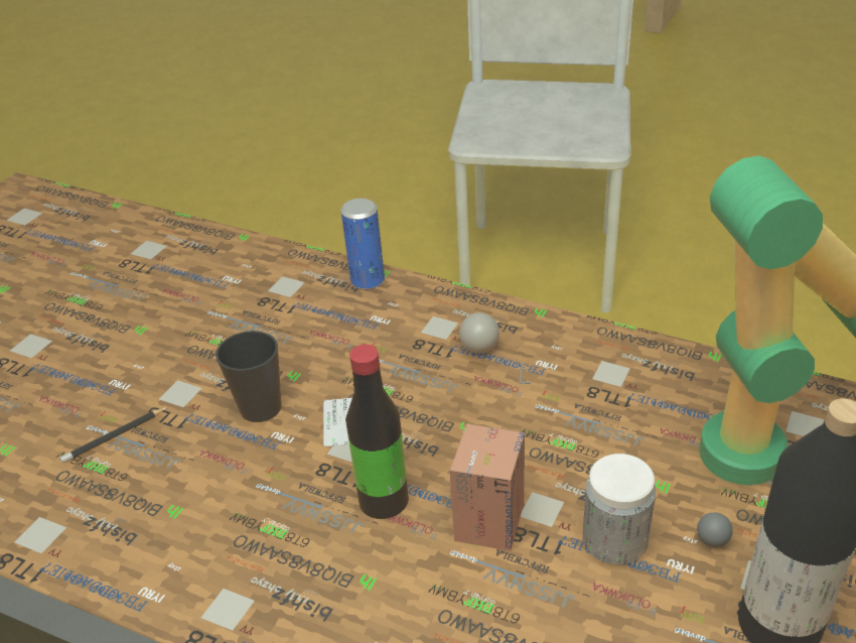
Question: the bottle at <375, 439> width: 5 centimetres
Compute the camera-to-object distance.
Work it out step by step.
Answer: Physical size: about 5.0 cm (your figure)
Opposite edges: (347, 435), (401, 428)
Size in pixels = sqrt((401 - 347)^2 + (435 - 428)^2) = 54 px
Focal length: about 960 px
Distance = focal length * physical size / size in pixels = 960 * 5.0 / 54 = 88.9 cm
